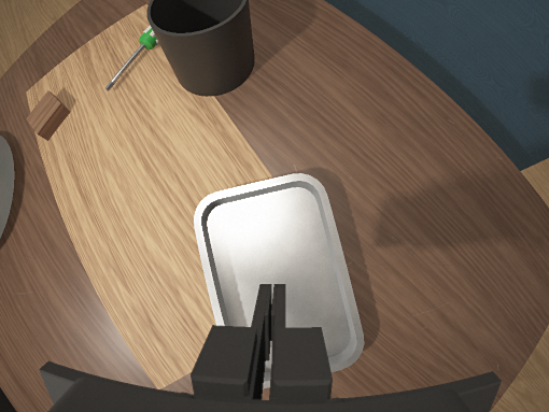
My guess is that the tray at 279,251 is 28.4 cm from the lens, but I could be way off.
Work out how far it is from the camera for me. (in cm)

25.8

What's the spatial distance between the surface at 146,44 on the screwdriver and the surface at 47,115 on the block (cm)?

13.7

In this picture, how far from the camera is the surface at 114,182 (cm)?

27.4

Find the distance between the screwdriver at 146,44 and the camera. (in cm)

28.7

